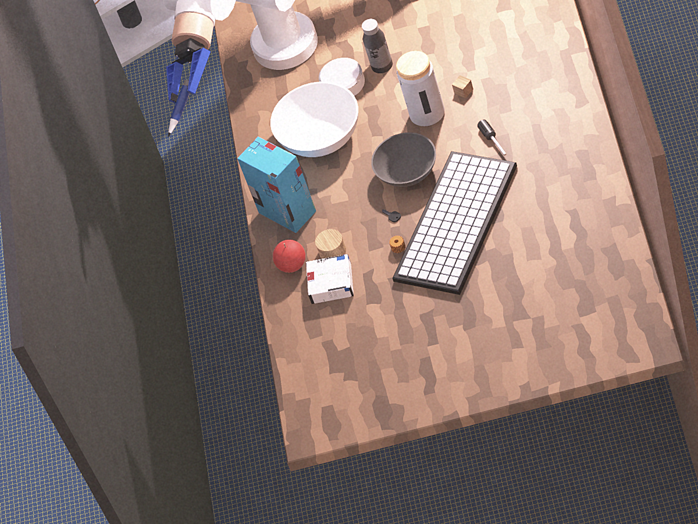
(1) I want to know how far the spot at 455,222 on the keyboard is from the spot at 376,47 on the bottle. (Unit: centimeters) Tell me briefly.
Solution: Just about 43 cm.
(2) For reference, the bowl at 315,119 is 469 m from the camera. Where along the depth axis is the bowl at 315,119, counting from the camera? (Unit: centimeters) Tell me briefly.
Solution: I think there's been a mix-up: it looks like 469 cm, not 469 m.
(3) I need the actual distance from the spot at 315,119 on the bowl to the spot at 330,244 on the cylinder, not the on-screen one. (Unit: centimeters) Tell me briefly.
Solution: Roughly 33 cm.
